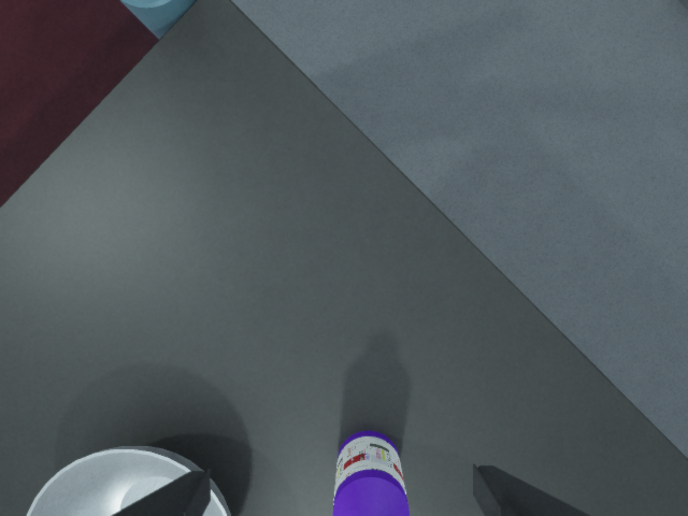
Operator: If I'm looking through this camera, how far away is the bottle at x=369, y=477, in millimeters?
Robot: 420mm
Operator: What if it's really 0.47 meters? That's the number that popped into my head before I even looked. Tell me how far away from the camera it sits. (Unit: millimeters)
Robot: 420mm
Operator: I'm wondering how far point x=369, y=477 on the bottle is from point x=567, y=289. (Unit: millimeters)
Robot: 1184mm
